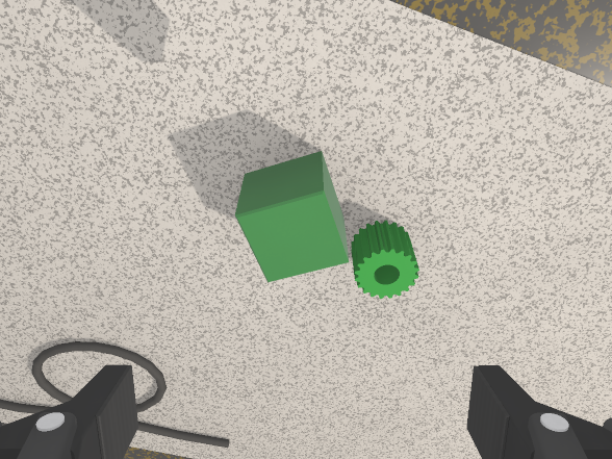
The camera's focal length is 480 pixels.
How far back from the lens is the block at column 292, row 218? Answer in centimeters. 16.7
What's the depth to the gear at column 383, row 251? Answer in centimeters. 19
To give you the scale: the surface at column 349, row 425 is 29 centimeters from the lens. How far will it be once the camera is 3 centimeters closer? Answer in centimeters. 26
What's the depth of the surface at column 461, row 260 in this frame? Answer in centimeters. 21.8
